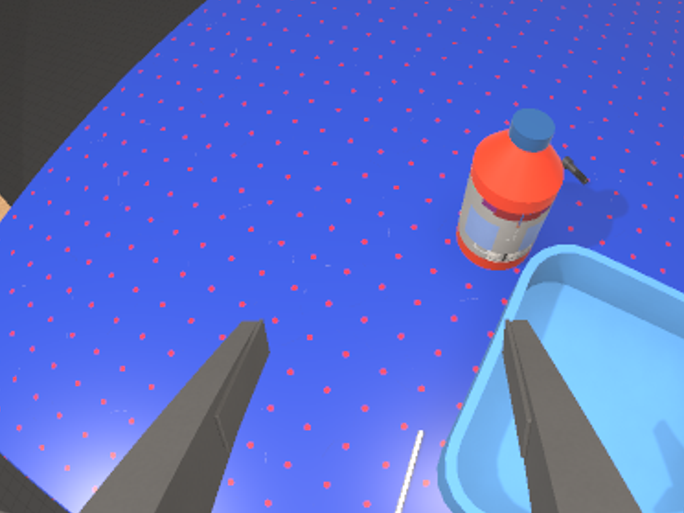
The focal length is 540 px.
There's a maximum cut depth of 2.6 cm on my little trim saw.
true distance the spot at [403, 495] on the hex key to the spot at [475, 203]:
23 cm
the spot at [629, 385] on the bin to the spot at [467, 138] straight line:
29 cm
